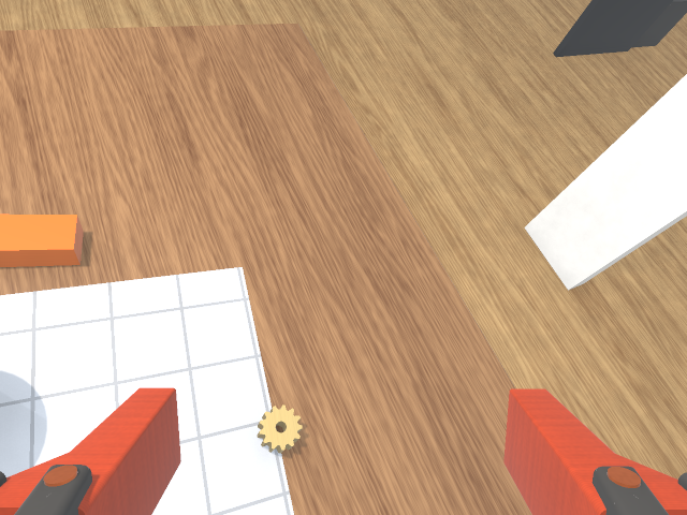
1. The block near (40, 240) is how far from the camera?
303 millimeters
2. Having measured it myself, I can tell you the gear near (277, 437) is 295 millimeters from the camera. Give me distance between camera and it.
295 millimeters
